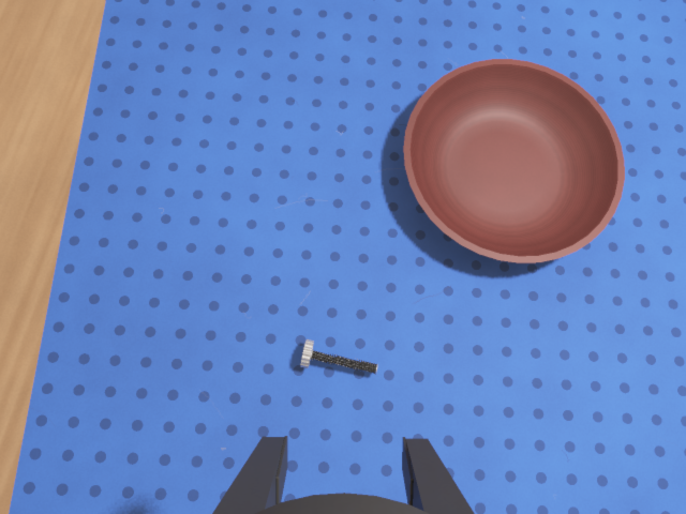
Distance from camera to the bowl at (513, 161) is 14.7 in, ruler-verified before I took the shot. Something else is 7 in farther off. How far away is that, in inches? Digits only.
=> 21.7
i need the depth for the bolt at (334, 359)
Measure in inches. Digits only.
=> 12.9
